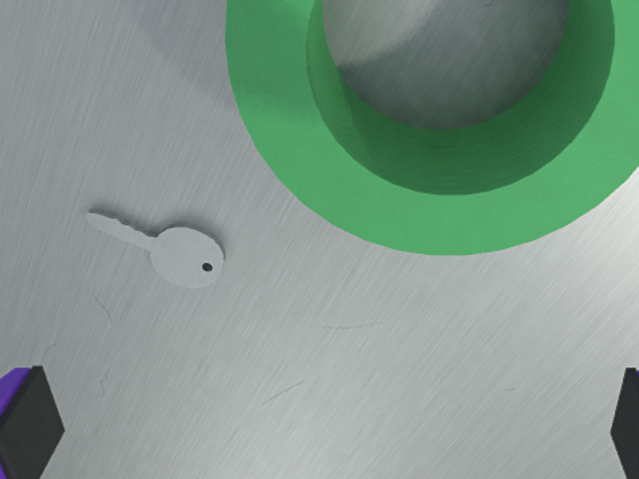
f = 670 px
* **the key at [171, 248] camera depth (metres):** 0.254
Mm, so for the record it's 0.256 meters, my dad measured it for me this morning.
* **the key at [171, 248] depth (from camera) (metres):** 0.256
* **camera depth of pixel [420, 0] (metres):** 0.204
